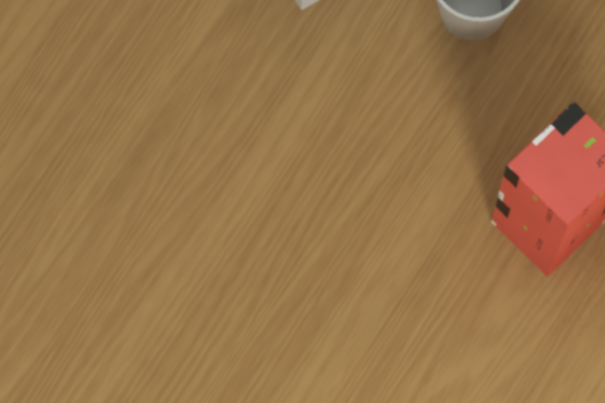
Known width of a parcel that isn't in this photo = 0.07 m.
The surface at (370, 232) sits 2.03 m from the camera.
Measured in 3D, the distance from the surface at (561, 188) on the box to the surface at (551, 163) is 0.02 m.
